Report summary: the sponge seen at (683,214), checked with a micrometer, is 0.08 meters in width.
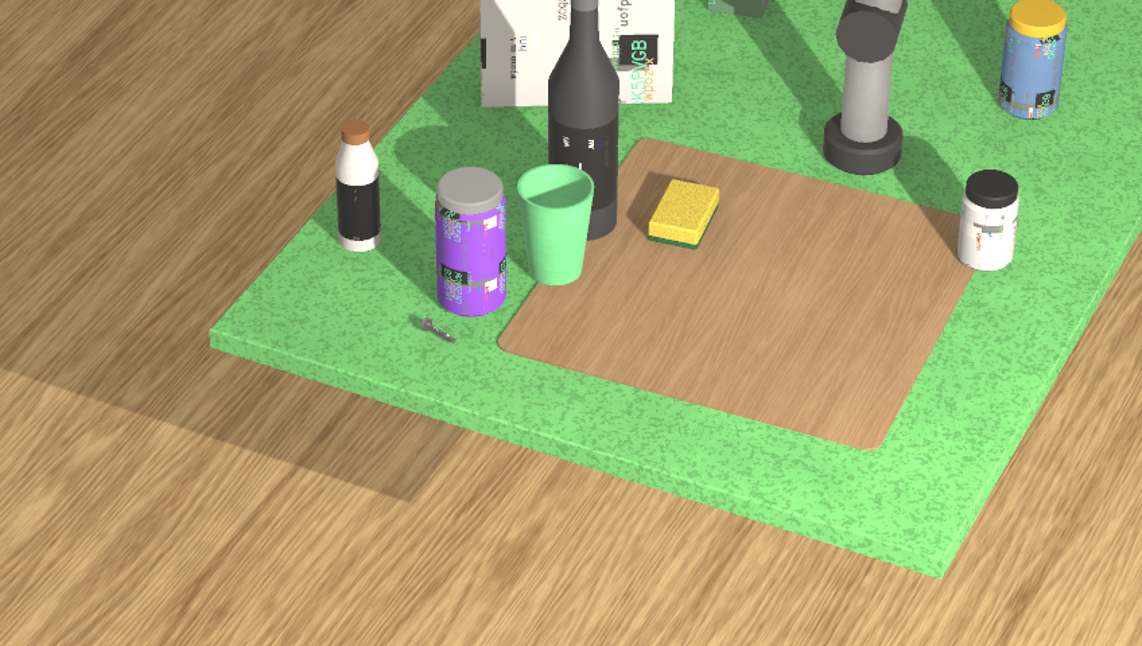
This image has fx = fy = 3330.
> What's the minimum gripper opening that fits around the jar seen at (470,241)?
~0.09 meters
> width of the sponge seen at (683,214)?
0.08 meters
